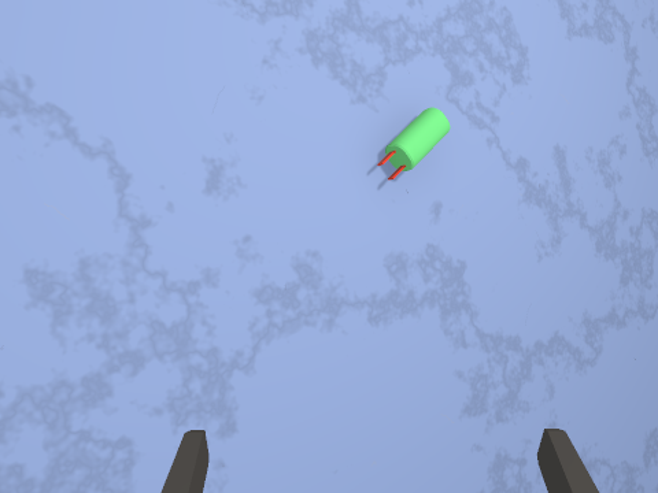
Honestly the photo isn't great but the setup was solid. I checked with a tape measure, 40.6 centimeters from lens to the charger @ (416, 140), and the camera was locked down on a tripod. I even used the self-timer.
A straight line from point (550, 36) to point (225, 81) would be 31.3 centimeters long.
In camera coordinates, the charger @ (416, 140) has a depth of 40.6 centimeters.
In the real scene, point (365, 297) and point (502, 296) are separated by 13.2 centimeters, point to point.
